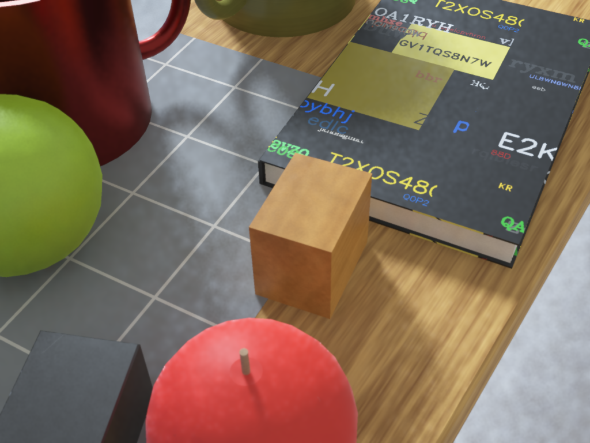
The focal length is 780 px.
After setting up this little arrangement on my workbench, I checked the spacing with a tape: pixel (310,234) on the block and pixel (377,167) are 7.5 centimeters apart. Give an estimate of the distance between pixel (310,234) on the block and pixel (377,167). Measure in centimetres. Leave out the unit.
7.5
